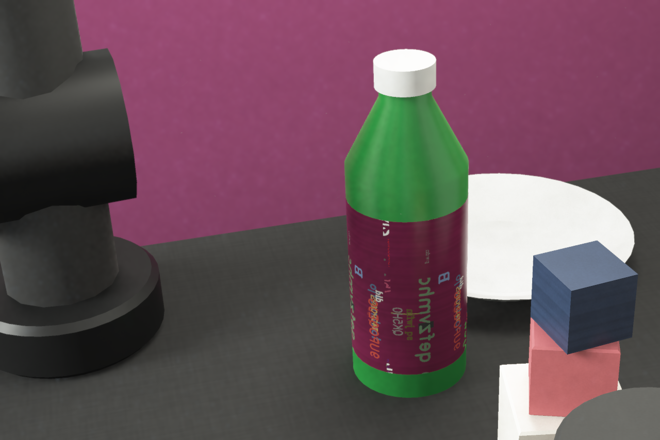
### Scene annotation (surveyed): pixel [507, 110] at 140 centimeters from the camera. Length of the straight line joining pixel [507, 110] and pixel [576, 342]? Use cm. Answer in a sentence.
It comes to 84.6 centimeters.

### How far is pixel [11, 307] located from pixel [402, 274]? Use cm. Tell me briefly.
30.8 centimeters

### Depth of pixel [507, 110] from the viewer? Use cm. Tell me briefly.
From what you told me, 140 centimeters.

